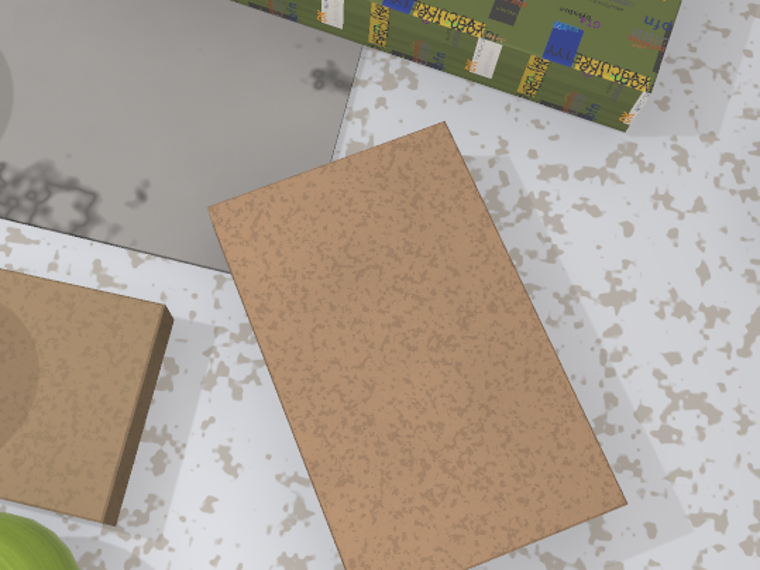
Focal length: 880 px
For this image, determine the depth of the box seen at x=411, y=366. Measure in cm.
29.8 cm
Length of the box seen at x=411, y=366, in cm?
14.8 cm
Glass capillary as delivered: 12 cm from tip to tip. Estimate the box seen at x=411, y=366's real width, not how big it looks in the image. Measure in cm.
9.3 cm
